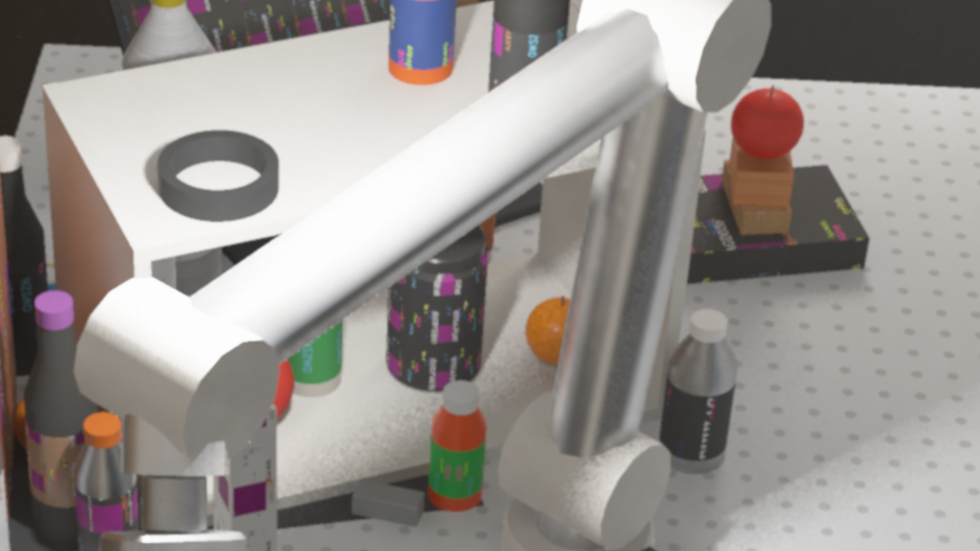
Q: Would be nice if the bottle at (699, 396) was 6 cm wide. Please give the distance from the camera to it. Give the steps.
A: Physical size: about 5.7 cm
Endpoints: (666, 386), (733, 396)
Apparent size = sqrt((733 - 666)^2 + (396 - 386)^2) = 68 px
Focal length: about 2550 px
Depth = focal length * physical size / apparent size = 2550 * 5.7 / 68 = 213.8 cm
